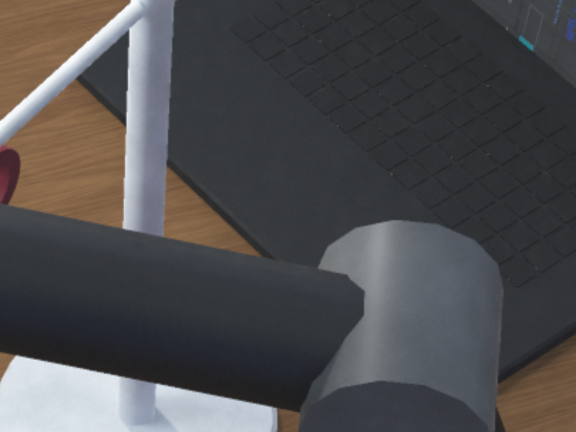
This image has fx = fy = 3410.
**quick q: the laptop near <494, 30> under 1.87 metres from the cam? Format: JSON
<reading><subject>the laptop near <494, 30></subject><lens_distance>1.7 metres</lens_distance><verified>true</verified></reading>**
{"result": true}

